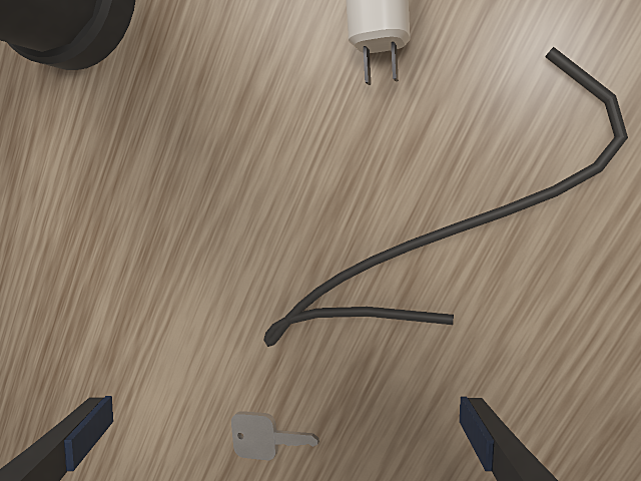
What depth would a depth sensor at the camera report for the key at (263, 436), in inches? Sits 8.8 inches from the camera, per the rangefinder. 8.8
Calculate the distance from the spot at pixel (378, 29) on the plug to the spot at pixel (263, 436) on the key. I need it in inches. 6.9
